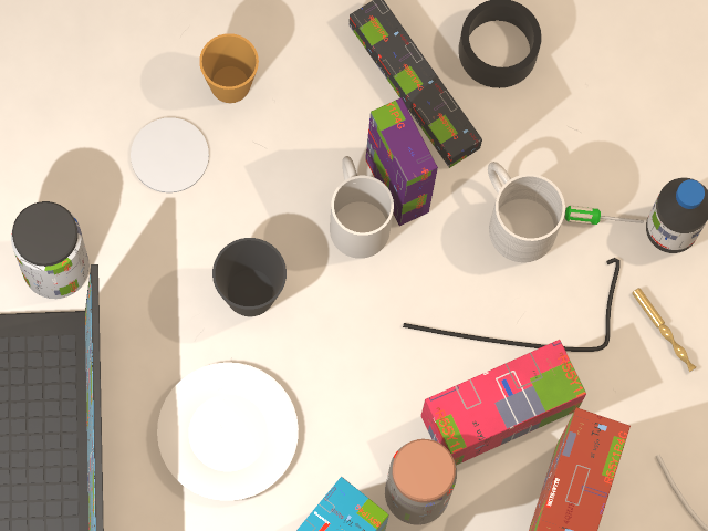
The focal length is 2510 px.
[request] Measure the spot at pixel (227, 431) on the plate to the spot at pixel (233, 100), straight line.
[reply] 39 cm
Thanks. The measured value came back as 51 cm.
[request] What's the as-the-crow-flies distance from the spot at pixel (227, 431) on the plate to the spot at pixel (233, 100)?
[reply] 51 cm
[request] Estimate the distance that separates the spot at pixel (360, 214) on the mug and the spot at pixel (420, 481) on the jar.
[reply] 49 cm
